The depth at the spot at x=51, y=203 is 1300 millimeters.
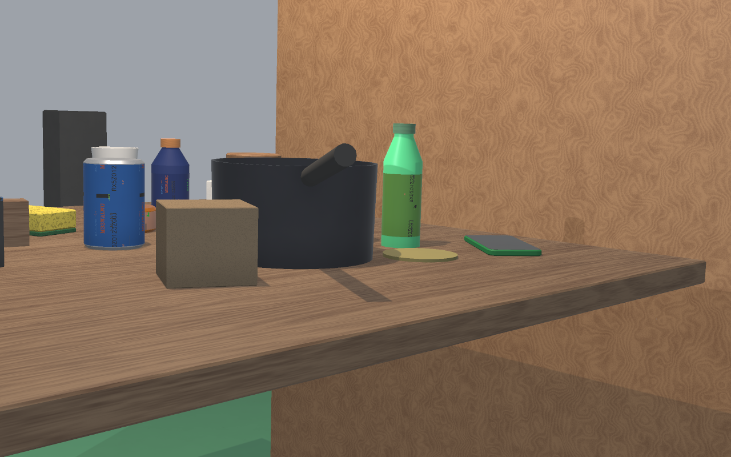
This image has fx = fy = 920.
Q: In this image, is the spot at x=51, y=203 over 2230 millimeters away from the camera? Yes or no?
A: No
